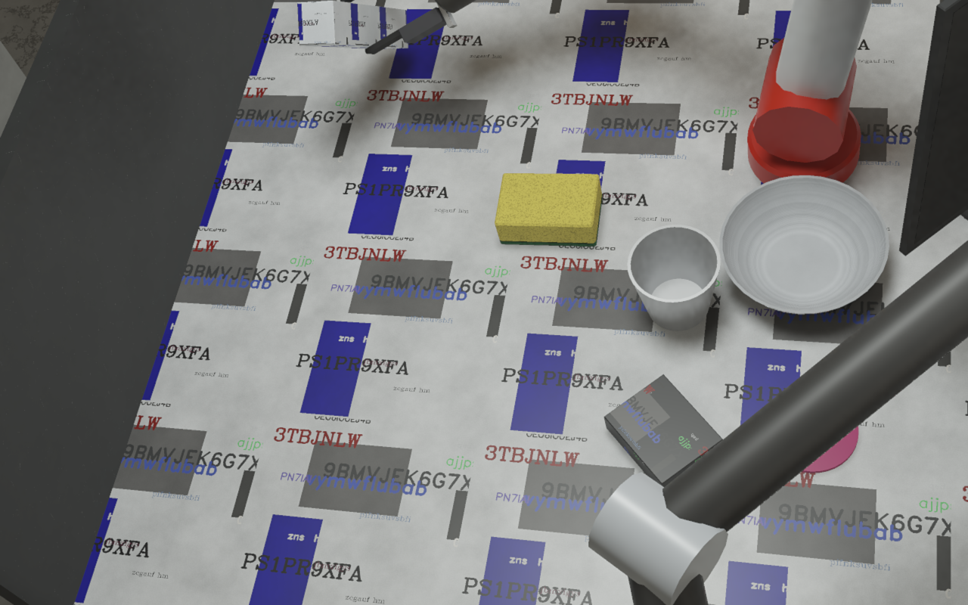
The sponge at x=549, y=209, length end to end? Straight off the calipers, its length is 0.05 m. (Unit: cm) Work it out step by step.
True span ≈ 5.0 cm (your figure)
So the length is 5.0 cm.
